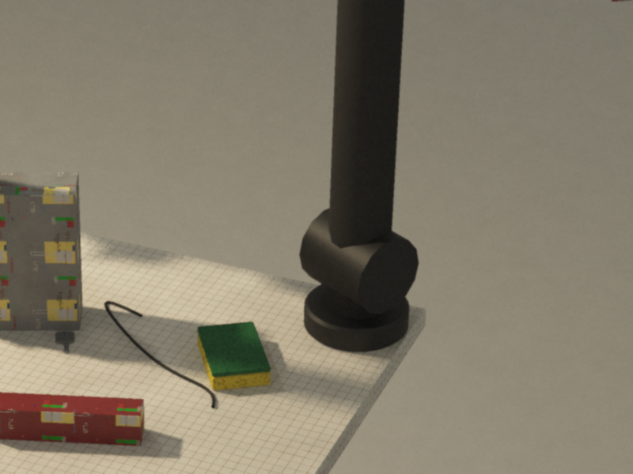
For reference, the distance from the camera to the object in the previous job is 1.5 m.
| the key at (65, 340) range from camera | 2.69 m |
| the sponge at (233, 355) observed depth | 2.63 m |
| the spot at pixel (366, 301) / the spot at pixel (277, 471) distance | 0.29 m |
